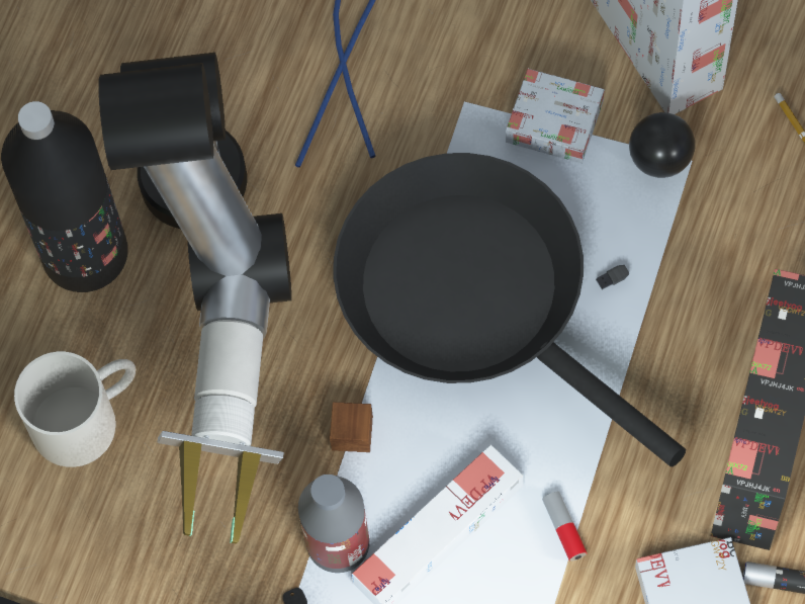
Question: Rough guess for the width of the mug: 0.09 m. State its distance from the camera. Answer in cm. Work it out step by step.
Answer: Actual size: about 9.6 cm
Endpoints: (15, 403), (113, 415)
Apparent size = sqrt((113 - 15)^2 + (415 - 403)^2) = 99 px
Focal length: about 2750 px
Depth = focal length * actual size / apparent size = 2750 * 9.6 / 99 = 266.7 cm
